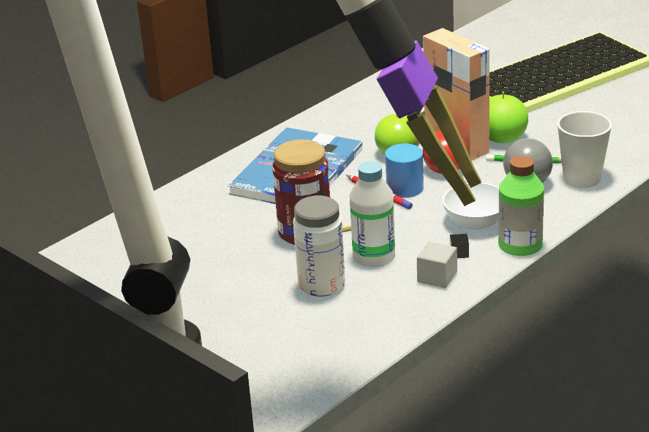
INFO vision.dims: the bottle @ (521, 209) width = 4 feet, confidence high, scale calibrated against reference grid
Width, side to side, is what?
I think there's been a mix-up: it looks like 0.2 feet, not 4 feet.

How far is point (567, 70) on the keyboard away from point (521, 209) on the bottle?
1.7 feet

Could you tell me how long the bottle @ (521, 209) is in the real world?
0.4 feet

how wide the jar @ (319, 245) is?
0.2 feet

